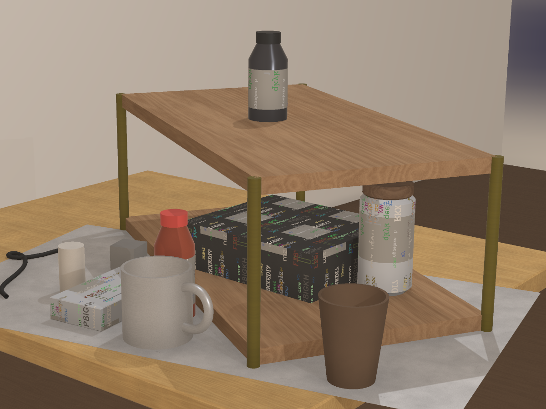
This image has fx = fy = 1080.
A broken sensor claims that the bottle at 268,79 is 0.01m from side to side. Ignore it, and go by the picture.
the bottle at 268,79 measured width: 0.05m
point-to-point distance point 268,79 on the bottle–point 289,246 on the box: 0.21m
